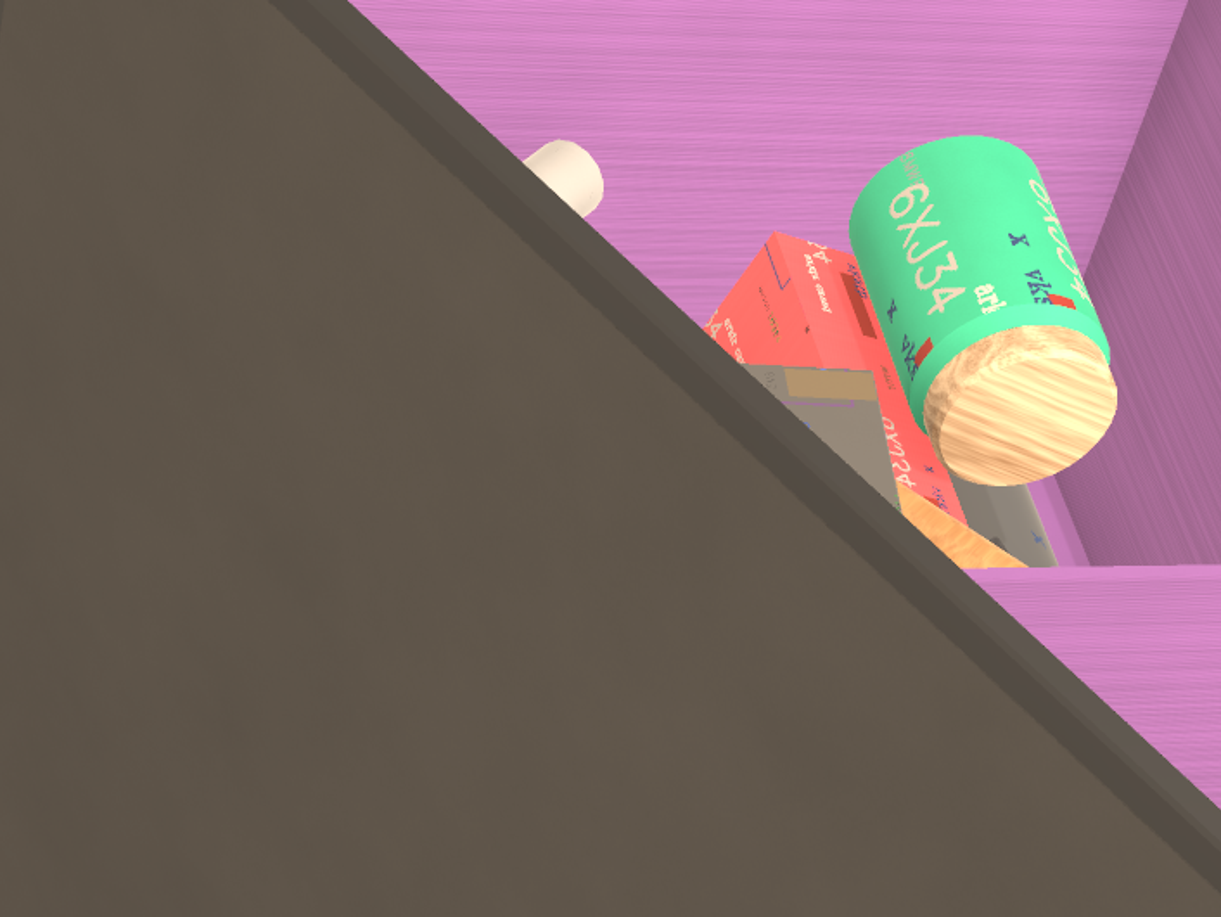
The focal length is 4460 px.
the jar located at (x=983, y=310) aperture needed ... 0.07 meters
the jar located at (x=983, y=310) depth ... 1.43 meters
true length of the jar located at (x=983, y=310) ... 0.12 meters
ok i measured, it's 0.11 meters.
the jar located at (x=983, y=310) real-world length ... 0.11 meters
